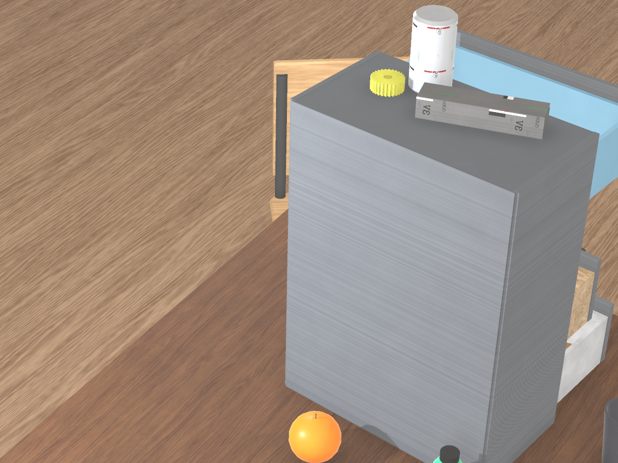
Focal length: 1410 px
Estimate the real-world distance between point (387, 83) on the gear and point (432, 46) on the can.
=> 0.09 m.
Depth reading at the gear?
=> 2.1 m.
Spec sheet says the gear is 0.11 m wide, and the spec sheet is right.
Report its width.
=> 0.11 m.
